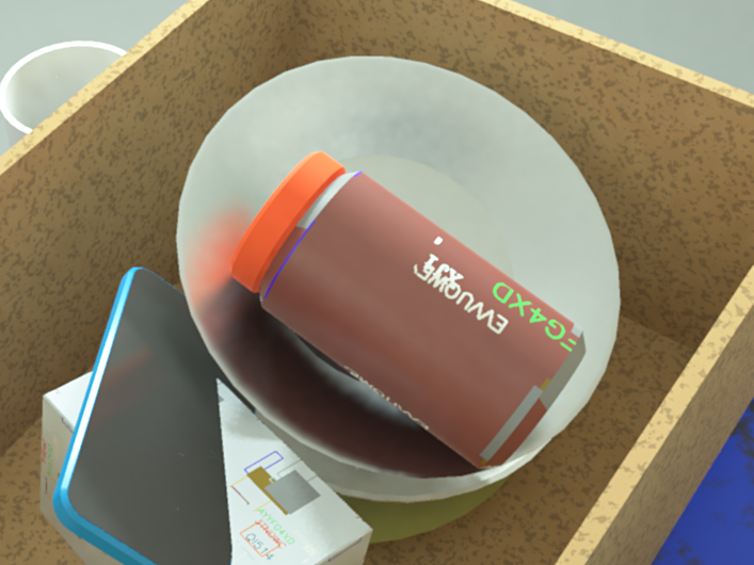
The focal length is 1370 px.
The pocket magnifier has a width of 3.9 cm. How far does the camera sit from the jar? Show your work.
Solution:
Actual size ≈ 6.7 cm
Edges: (355, 376), (456, 239)
Apparent size = √((456 − 355)² + (376 − 239)²) = 170 px
Distance = focal length × actual size ÷ apparent size = 1370 × 6.7 ÷ 170 = 54.0 cm
